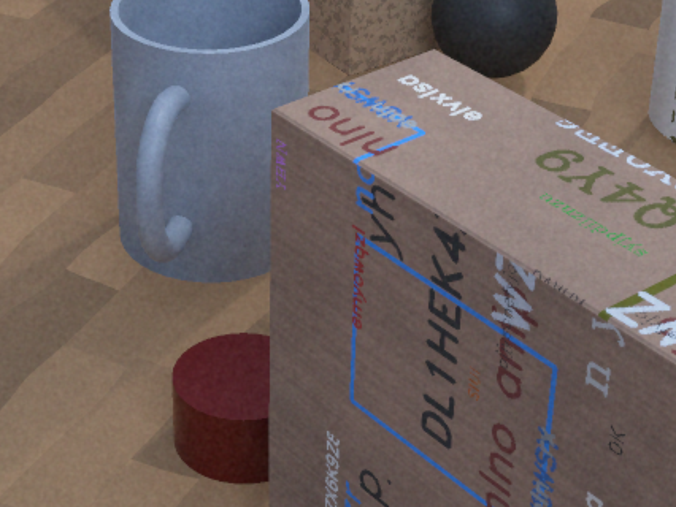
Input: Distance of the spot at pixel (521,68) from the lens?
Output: Relative to the camera, the spot at pixel (521,68) sits at a depth of 82.6 cm.
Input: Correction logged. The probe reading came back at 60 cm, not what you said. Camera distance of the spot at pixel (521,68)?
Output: The spot at pixel (521,68) is at a depth of 60 cm.
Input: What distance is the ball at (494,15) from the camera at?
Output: The z-distance from the camera to the ball at (494,15) is 58.4 cm.
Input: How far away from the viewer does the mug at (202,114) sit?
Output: The z-distance from the camera to the mug at (202,114) is 47.7 cm.
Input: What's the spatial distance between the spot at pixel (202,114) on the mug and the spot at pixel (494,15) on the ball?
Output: From the spot at pixel (202,114) on the mug to the spot at pixel (494,15) on the ball it is 14.2 cm.
